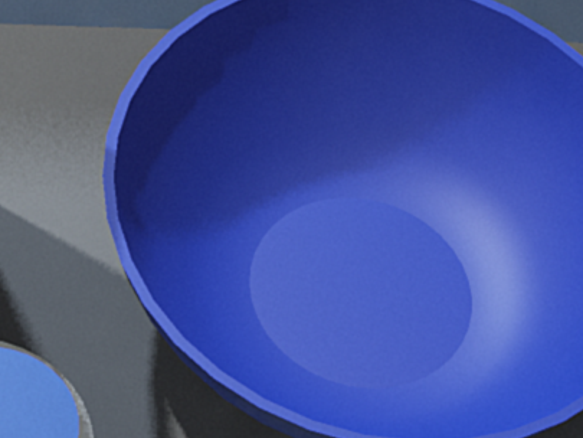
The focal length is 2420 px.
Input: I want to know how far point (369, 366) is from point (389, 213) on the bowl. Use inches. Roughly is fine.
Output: 2 in
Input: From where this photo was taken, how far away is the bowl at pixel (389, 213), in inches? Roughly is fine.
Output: 29 in
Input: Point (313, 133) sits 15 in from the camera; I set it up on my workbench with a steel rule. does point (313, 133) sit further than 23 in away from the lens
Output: No
